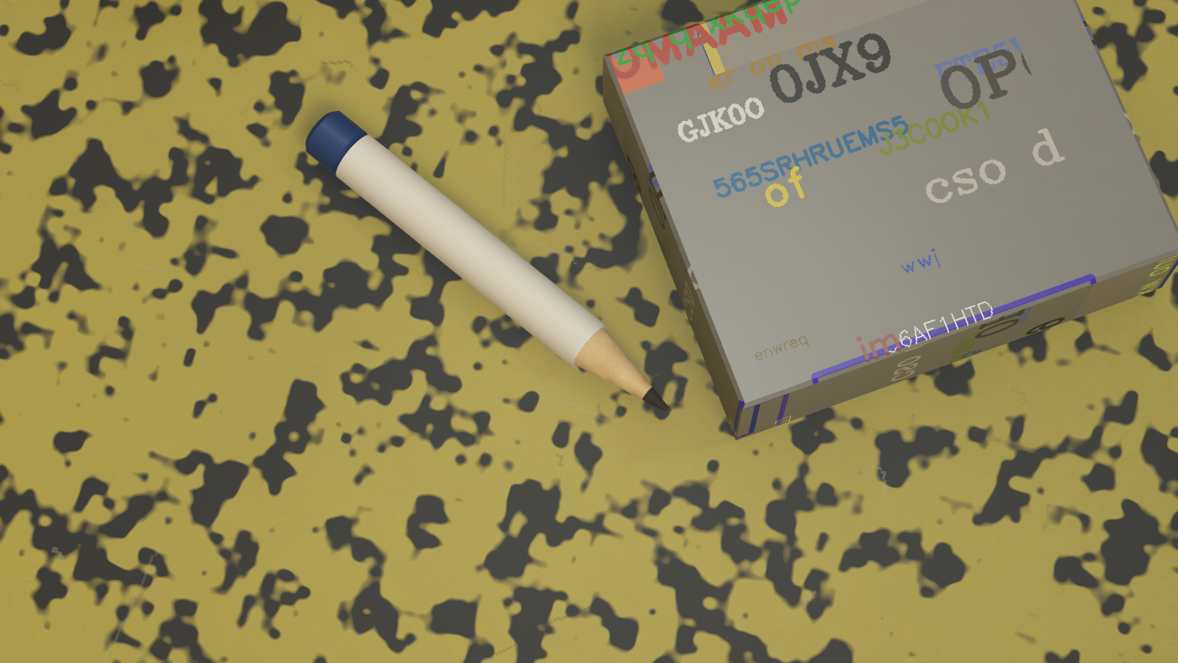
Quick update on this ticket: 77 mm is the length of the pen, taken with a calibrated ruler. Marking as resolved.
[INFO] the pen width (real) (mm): 9
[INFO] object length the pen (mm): 77
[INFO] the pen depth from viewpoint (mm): 458
